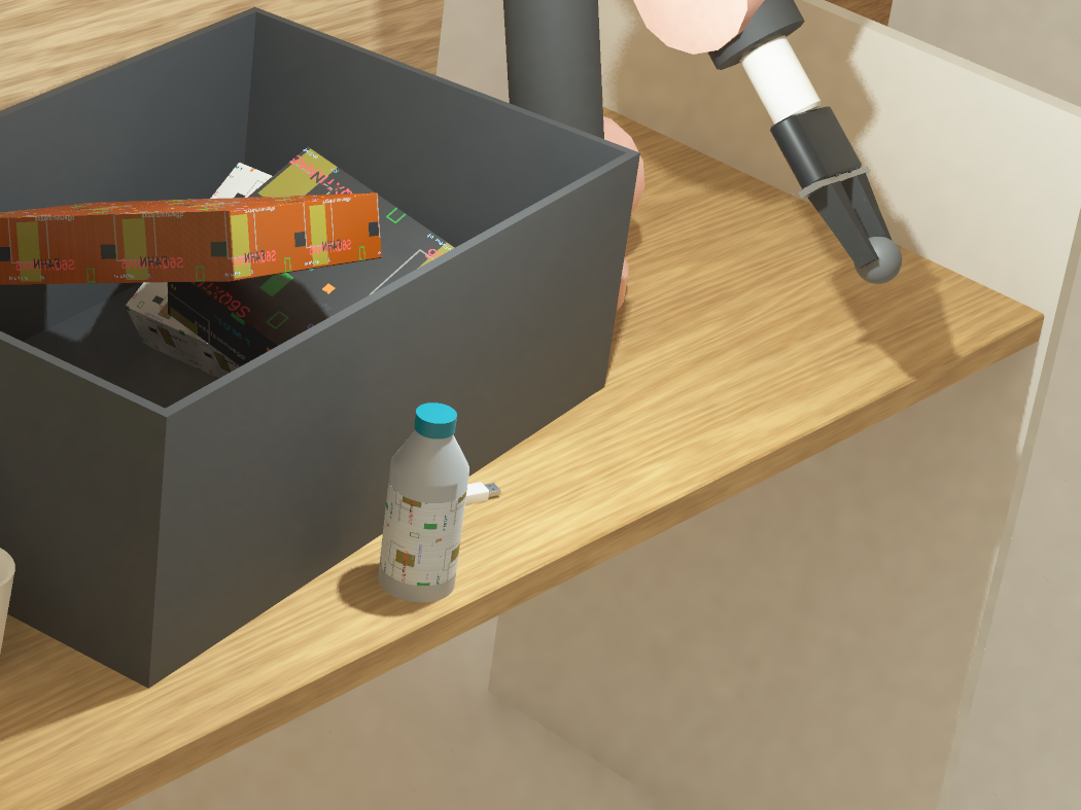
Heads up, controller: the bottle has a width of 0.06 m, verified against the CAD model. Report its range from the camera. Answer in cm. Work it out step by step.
True size ≈ 6.0 cm (given)
Endpoints: (387, 498), (464, 507)
Size in the image = √((464 − 387)² + (507 − 498)²) = 78 px
Focal length ≈ 2890 px
Distance = focal length × true size / size in the image = 2890 × 6.0 / 78 = 222.3 cm
